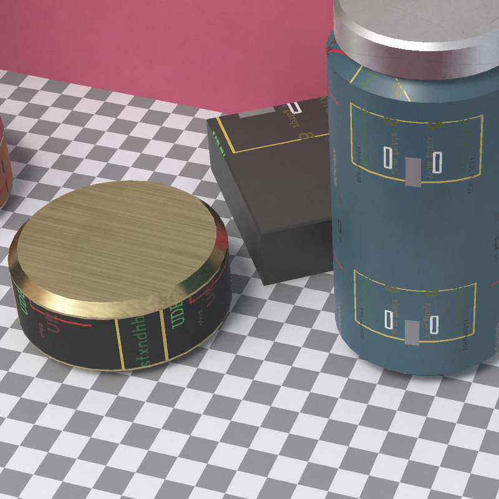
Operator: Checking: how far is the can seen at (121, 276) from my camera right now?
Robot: 592 mm.
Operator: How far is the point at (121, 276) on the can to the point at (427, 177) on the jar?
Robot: 133 mm.
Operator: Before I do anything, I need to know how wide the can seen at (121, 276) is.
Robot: 83 mm.
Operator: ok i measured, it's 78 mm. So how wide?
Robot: 78 mm.
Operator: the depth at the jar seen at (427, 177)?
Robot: 503 mm.
